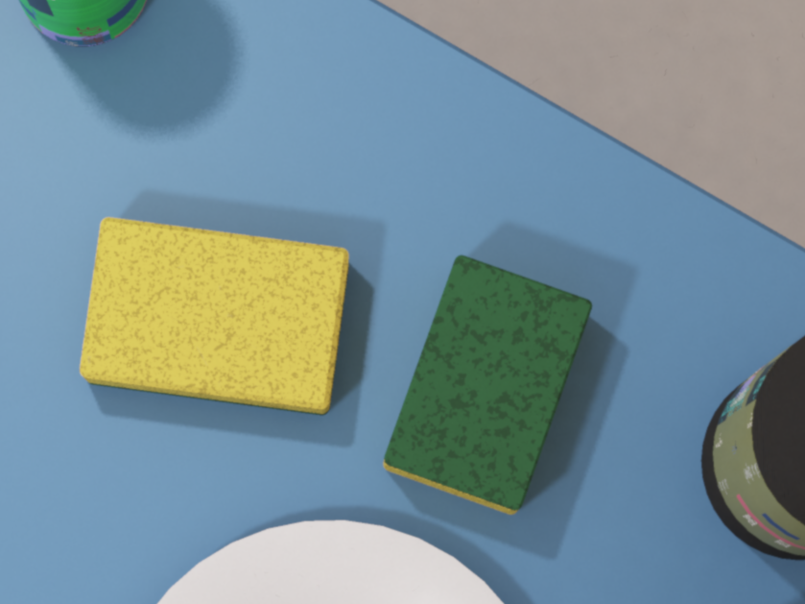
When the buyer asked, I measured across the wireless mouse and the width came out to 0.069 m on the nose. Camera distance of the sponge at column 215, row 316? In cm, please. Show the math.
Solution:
True size: about 6.4 cm
Edge pixels: (203, 398), (225, 232)
Size in pixels = sqrt((225 - 203)^2 + (398 - 232)^2) = 167 px
Focal length: about 3020 px
Distance from the camera = focal length * true size / size in pixels = 3020 * 6.4 / 167 = 115.7 cm
